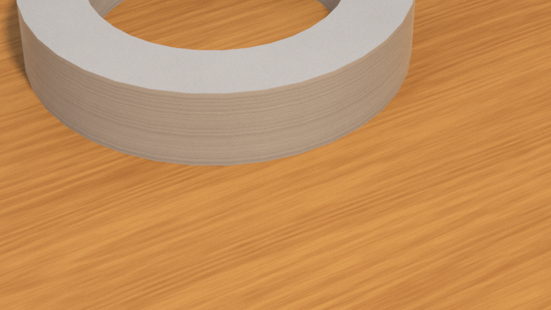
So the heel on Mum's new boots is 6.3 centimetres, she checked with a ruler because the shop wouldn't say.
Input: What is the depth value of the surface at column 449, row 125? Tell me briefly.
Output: Somewhere near 40.2 centimetres.
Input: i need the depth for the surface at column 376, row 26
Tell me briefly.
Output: It's roughly 39.7 centimetres from the lens.
